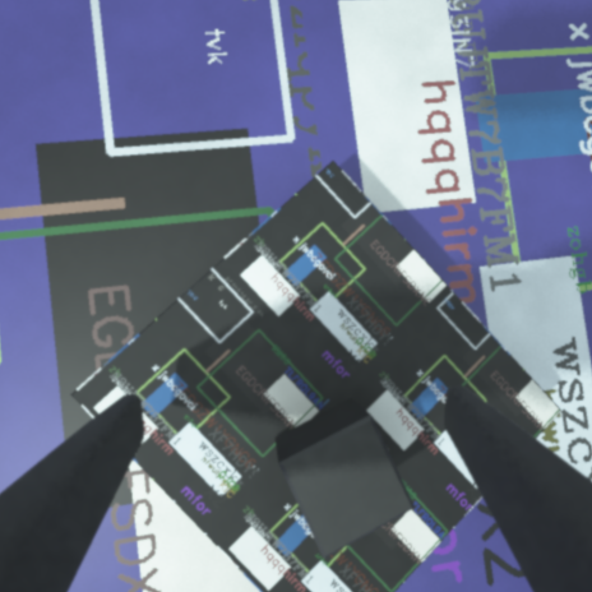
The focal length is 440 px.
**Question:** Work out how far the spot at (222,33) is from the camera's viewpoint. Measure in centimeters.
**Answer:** 19.5cm

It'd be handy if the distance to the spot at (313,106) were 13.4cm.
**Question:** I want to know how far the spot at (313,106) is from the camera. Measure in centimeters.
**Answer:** 19.7cm

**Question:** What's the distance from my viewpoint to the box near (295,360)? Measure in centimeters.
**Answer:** 16.7cm

